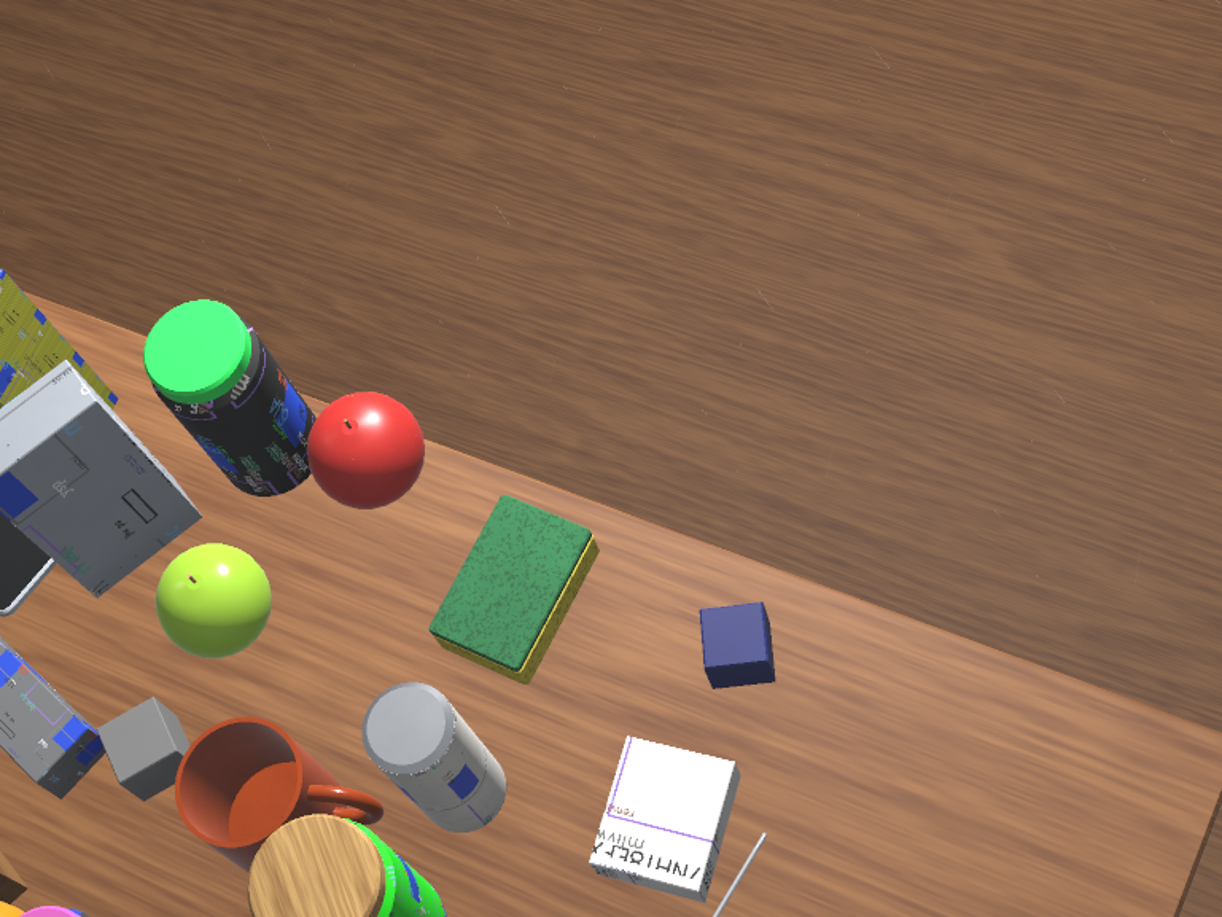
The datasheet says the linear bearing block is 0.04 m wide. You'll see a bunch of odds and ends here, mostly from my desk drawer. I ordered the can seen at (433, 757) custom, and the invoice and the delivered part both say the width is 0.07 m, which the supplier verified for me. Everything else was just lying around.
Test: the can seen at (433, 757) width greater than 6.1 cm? Yes.
